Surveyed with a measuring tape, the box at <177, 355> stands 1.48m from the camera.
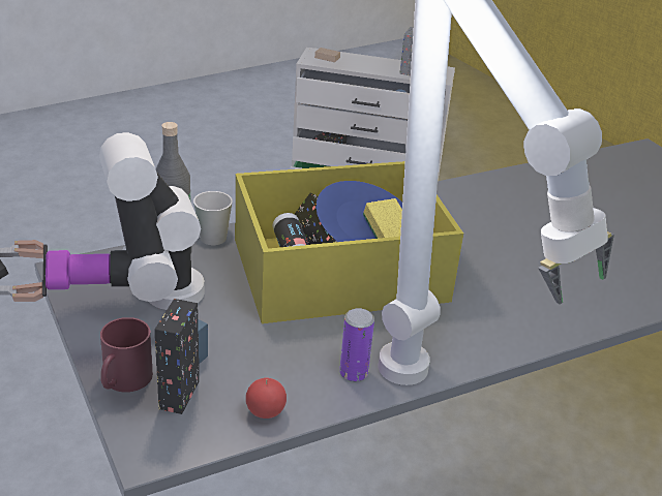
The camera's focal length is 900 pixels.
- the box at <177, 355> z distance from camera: 1.48m.
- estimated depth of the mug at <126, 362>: 1.55m.
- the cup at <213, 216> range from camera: 1.93m.
